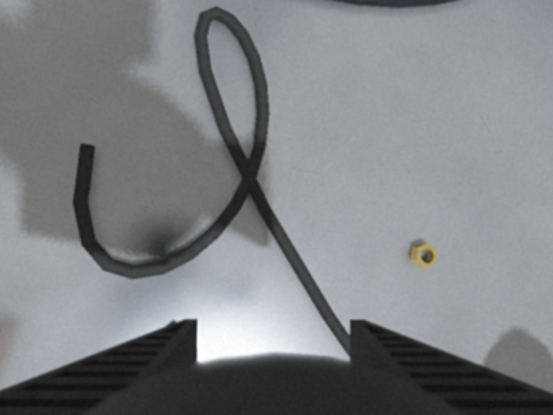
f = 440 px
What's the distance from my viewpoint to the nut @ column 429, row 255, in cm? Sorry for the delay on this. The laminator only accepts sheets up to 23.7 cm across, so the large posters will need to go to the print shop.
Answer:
25.4 cm
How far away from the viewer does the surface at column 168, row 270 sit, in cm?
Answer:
21.6 cm
